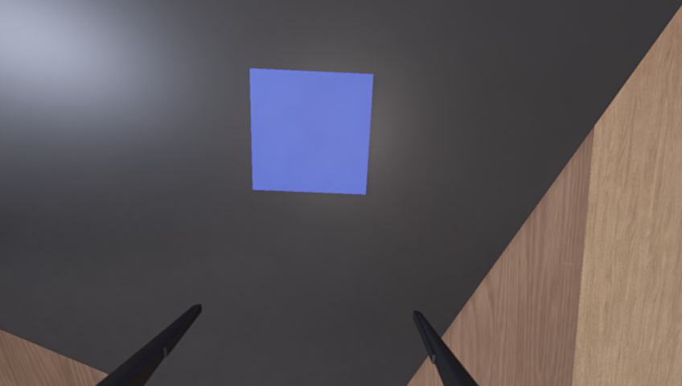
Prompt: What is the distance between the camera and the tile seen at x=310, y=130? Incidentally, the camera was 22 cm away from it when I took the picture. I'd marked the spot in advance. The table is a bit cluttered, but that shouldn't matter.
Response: 22 cm

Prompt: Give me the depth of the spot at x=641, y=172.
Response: approx. 119.2 cm

